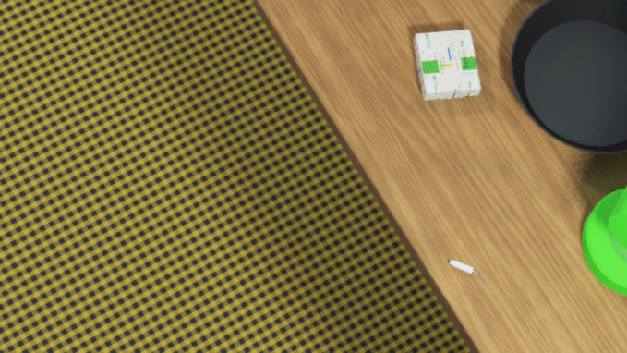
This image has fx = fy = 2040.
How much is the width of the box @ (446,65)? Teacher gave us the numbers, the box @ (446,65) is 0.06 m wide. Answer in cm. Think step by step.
Actual span = 6.0 cm (from the question)
Answer: 6.0 cm
